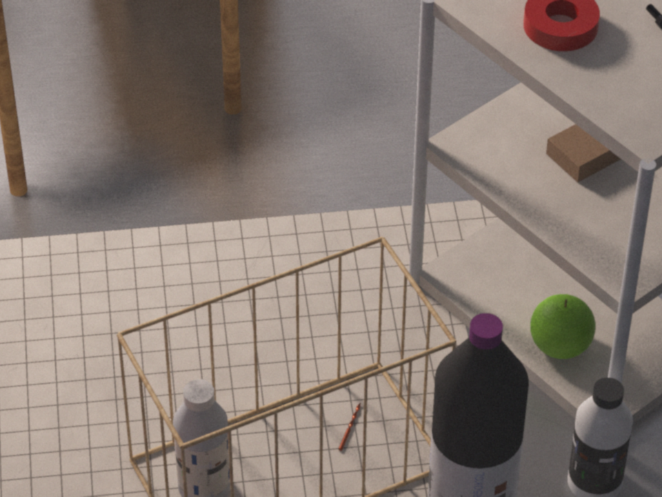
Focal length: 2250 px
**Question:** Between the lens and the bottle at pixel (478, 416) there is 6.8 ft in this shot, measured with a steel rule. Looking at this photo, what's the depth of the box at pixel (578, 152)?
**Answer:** roughly 7.5 ft

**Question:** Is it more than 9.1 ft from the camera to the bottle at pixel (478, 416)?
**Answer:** no

